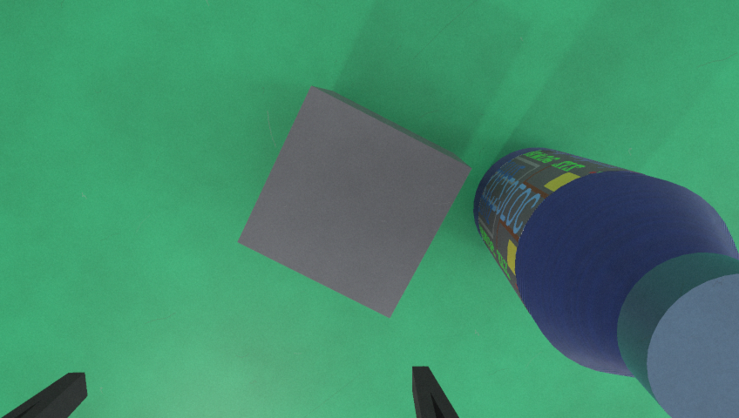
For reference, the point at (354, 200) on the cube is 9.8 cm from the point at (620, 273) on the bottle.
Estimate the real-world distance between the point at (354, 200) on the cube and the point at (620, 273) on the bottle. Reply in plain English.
I get 9.8 cm.

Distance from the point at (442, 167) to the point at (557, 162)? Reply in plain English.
I get 4.1 cm.

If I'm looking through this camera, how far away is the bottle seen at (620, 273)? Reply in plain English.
12.4 cm.

